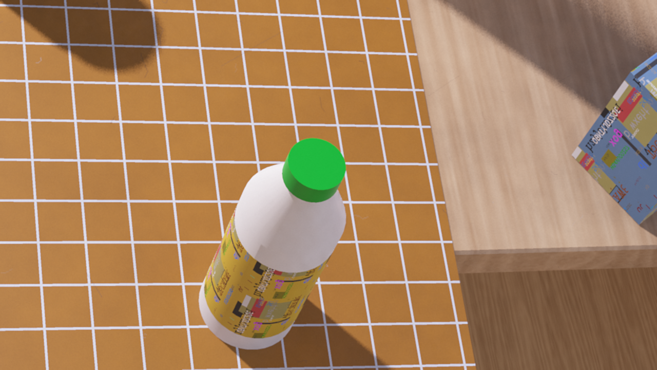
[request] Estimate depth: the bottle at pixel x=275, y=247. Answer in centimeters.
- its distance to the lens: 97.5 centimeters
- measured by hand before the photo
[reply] 97.5 cm
